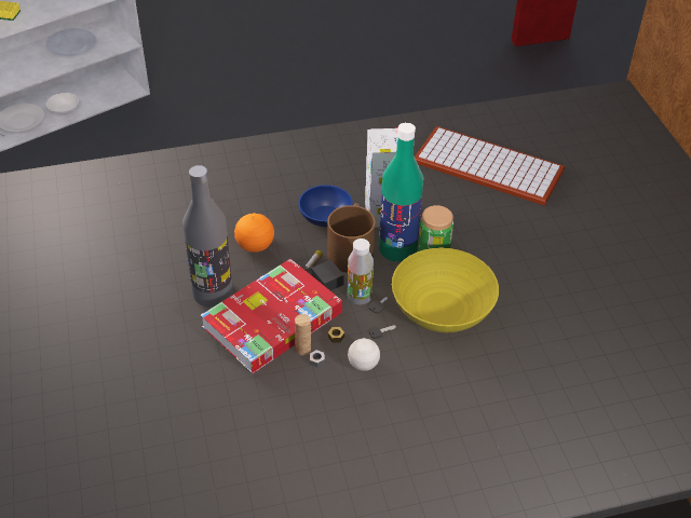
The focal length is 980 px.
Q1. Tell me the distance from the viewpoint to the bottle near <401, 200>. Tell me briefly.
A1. Estimated at 6 feet.

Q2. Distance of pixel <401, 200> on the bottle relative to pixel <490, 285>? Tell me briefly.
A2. ~0.8 feet

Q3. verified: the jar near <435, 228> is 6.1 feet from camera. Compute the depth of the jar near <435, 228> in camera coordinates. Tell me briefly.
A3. It's 6.1 feet.

